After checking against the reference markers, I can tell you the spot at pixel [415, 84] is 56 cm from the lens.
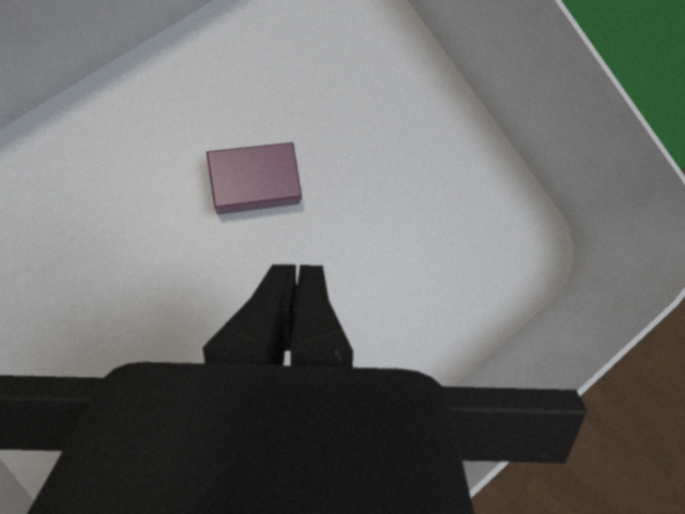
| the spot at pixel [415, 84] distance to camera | 56 cm. |
